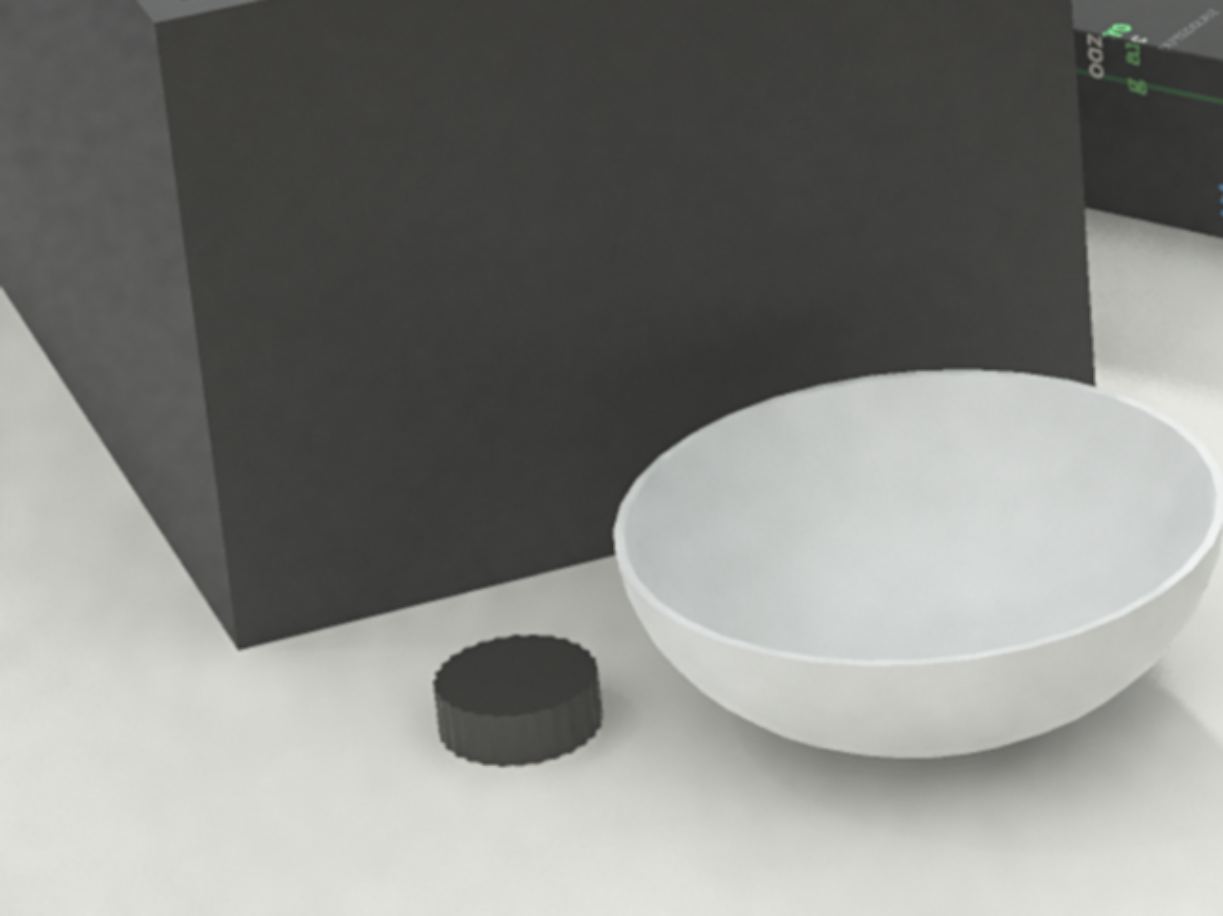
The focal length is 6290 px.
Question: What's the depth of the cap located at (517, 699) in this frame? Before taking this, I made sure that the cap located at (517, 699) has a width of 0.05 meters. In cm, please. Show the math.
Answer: Actual span = 5.0 cm (from the question)
Endpoints: (437, 710), (598, 691)
Span in the image = √((598 − 437)² + (710 − 691)²) = 162 px
Depth = focal length × actual span / span in the image = 6290 × 5.0 / 162 = 194.1 cm
